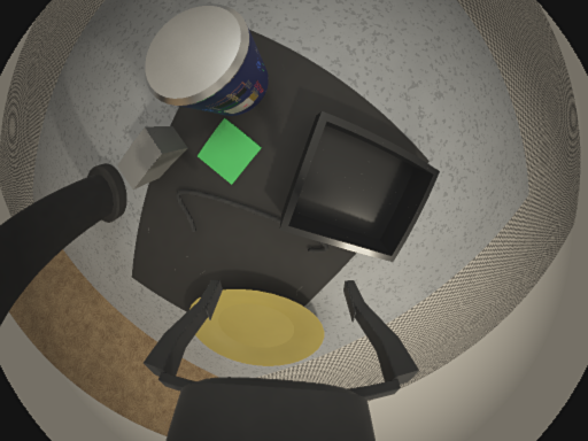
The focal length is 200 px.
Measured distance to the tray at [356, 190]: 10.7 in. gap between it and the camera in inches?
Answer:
10.7 in
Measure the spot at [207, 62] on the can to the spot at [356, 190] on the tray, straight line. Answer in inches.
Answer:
about 9.2 in
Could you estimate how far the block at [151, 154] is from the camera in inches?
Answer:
about 7.3 in
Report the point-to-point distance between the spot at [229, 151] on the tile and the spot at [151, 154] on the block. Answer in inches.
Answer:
about 4 in
